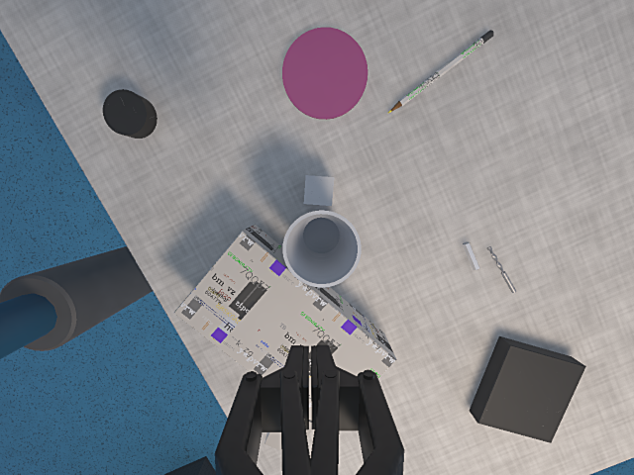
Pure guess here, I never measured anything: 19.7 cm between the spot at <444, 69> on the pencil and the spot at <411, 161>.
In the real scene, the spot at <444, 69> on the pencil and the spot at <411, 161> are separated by 9.5 cm, point to point.
